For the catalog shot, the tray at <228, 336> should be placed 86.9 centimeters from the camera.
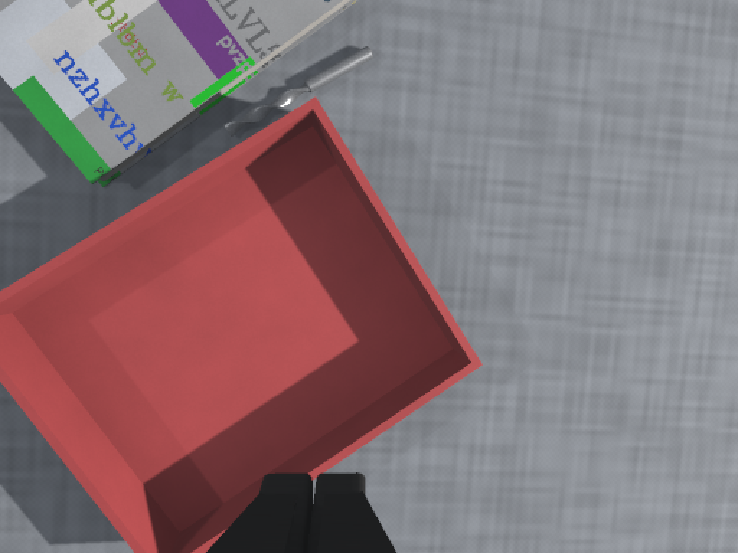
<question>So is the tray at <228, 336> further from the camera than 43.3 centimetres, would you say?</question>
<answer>no</answer>
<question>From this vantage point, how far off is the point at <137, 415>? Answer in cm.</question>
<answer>21.3 centimetres</answer>
